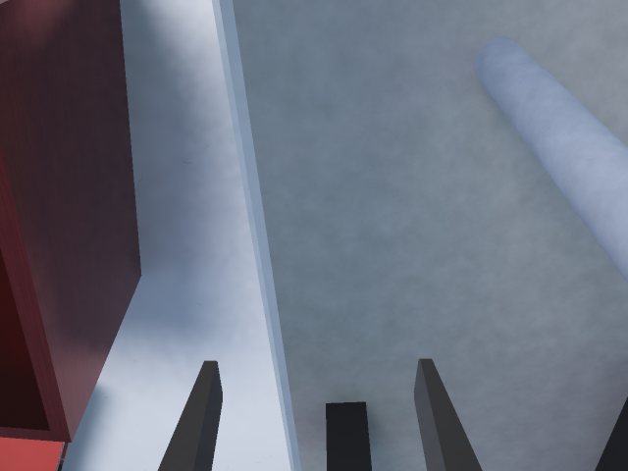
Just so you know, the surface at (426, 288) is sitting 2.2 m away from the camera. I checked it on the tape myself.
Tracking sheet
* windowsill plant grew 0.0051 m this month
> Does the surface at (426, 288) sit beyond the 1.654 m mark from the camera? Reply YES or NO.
YES.
